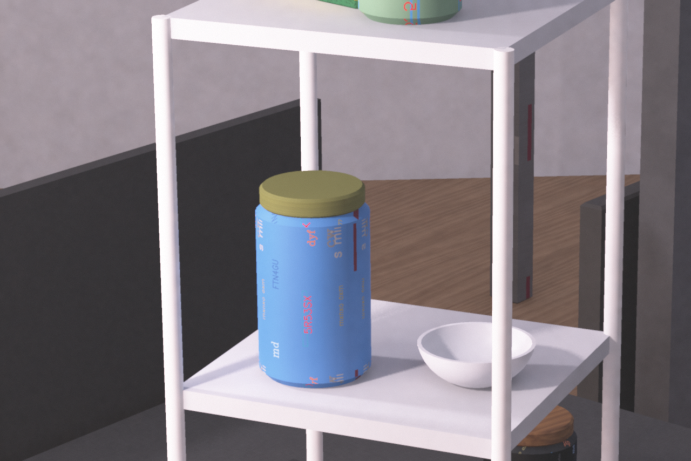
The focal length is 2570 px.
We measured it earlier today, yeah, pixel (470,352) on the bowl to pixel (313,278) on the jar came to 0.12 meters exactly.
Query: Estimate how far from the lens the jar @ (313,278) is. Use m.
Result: The camera is 1.5 meters from the jar @ (313,278).
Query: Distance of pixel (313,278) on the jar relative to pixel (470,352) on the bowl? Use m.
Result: It's 0.12 meters, as stated.
